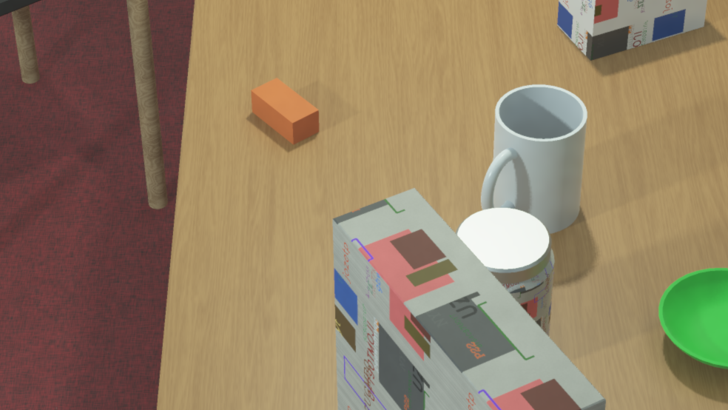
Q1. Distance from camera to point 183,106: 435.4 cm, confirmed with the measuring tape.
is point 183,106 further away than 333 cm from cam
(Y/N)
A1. Y.

